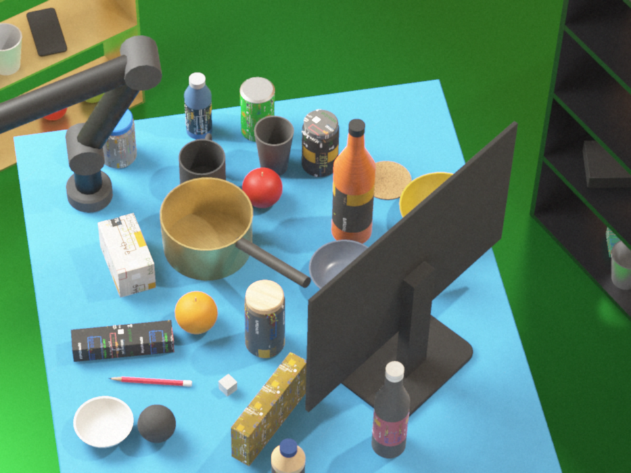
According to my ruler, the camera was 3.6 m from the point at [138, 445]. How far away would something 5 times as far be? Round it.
18 m
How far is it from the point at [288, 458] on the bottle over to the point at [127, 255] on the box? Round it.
0.5 m
